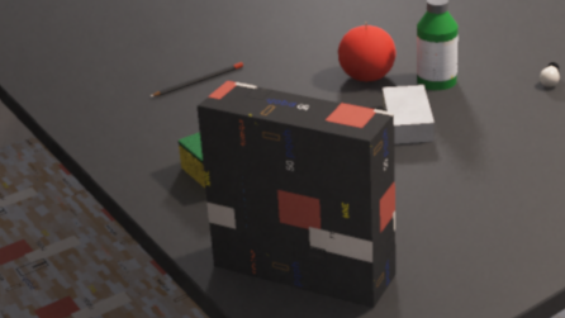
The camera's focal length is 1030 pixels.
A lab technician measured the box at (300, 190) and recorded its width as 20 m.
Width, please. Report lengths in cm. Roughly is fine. I think there's been a mix-up: it looks like 20cm, not 20 m.
